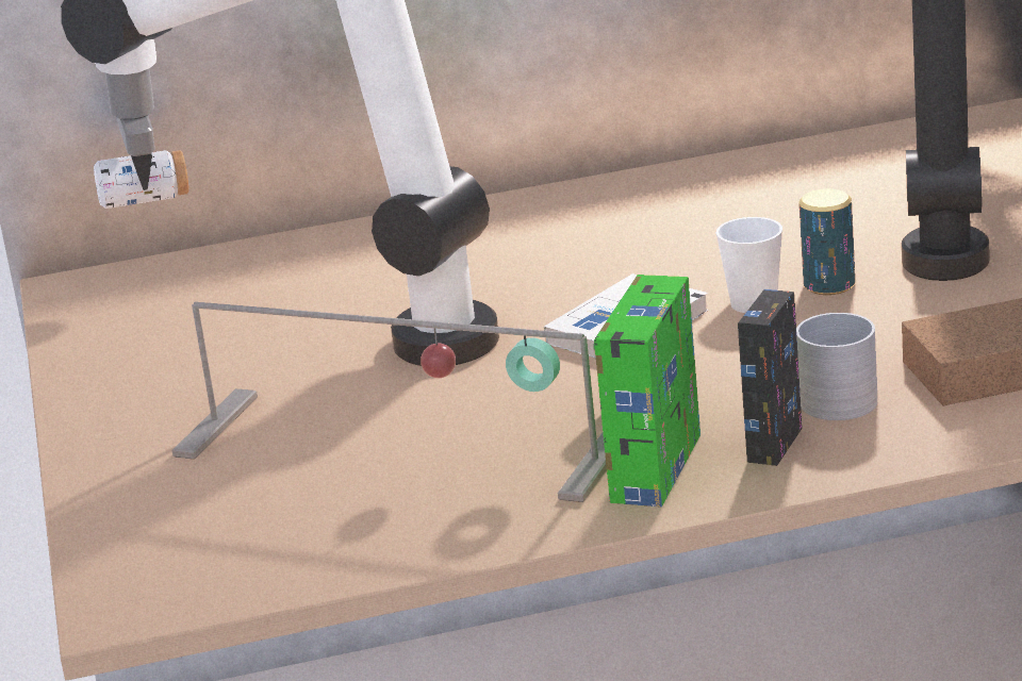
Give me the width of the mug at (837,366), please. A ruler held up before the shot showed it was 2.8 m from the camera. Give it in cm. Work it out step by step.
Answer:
Distance = 280.0 cm (your figure)
Opposite edges: (798, 368), (875, 364)
Size in the image = √((875 - 798)² + (368 - 364)²) = 77 px
Focal length ≈ 2430 px
Physical size = distance · size in the image / focal length = 280.0 · 77 / 2430 = 8.9 cm
